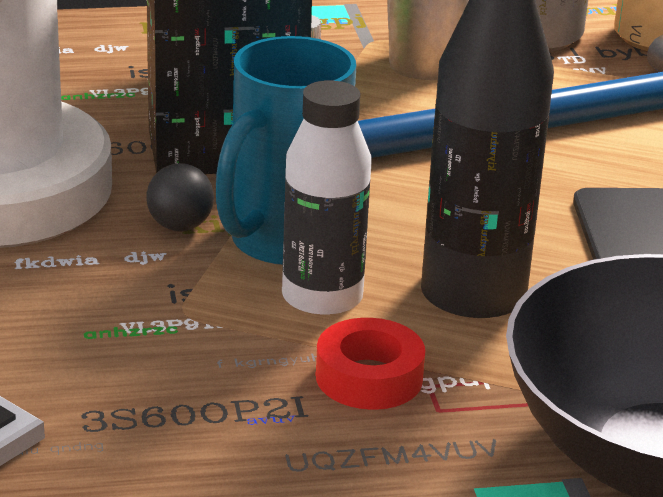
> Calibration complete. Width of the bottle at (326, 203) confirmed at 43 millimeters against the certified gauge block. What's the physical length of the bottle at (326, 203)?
124 millimeters
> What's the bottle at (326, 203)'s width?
43 millimeters
